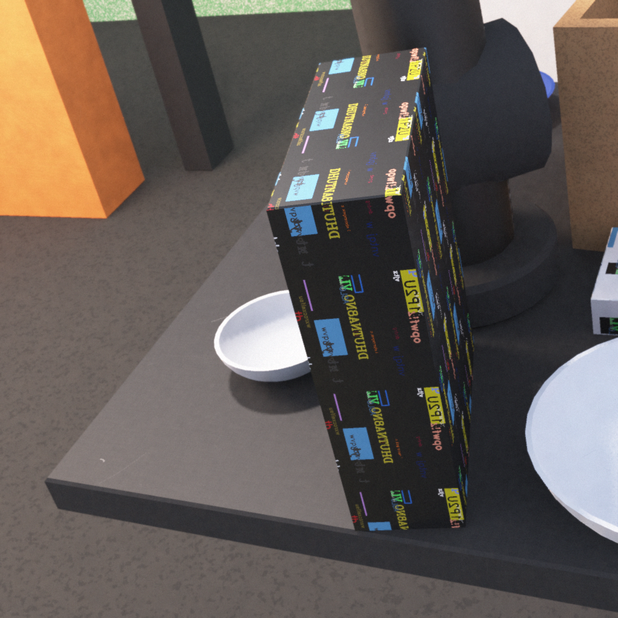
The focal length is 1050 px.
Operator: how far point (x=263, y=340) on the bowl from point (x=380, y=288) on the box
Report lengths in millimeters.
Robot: 274
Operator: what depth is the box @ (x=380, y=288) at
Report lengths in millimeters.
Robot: 487
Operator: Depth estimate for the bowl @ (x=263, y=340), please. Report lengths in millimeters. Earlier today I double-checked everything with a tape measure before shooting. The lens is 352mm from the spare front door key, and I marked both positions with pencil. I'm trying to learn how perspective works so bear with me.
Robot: 751
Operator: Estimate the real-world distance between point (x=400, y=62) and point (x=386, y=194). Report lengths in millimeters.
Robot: 146
